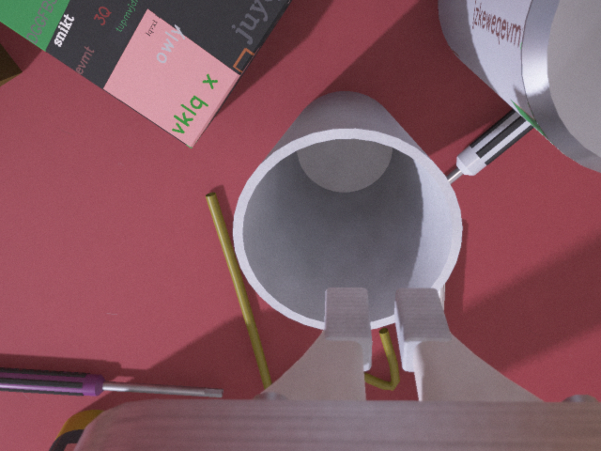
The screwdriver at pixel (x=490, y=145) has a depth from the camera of 0.234 m.
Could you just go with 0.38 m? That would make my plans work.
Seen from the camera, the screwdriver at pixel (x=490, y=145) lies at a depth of 0.234 m.
